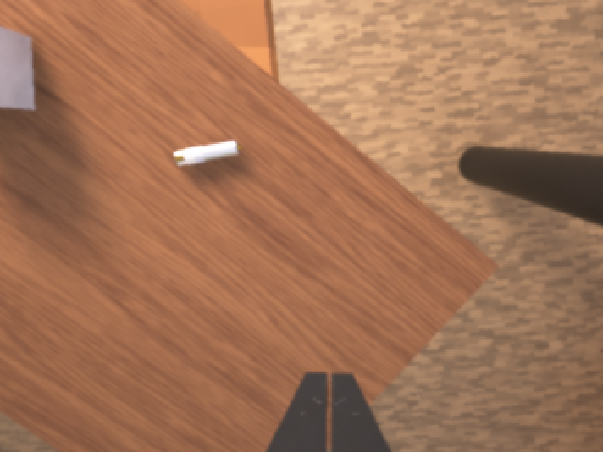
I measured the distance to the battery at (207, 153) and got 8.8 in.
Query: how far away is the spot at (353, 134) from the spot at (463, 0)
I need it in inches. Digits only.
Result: 11.6
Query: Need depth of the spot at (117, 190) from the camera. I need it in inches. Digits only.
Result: 9.4
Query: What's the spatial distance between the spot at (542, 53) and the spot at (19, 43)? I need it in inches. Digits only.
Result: 30.5
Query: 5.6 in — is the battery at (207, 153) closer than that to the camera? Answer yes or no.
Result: no
